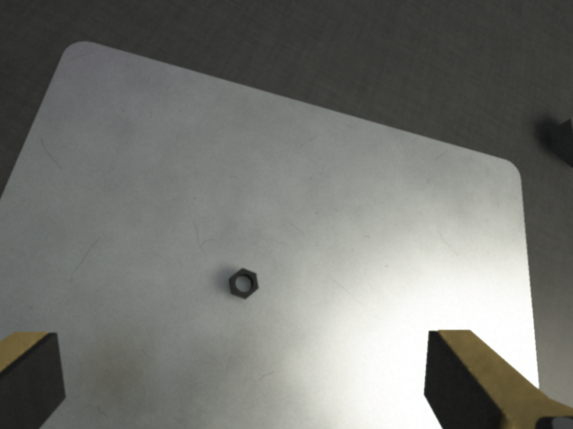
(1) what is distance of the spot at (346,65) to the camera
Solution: around 24.6 centimetres
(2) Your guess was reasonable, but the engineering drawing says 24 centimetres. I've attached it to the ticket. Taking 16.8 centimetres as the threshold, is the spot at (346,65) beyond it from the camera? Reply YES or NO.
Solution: YES
